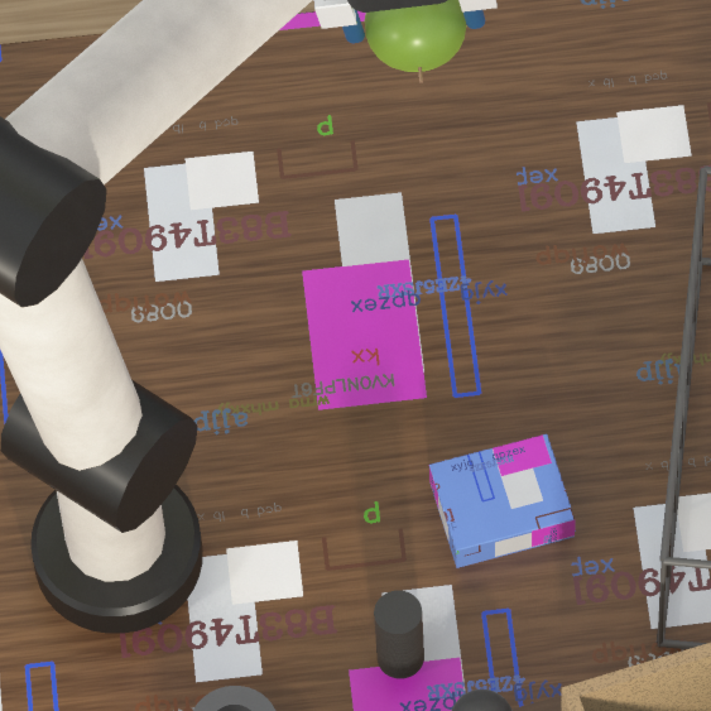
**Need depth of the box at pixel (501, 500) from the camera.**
3.54m

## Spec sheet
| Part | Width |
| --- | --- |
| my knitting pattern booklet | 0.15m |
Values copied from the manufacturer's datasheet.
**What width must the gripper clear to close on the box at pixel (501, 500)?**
0.08m

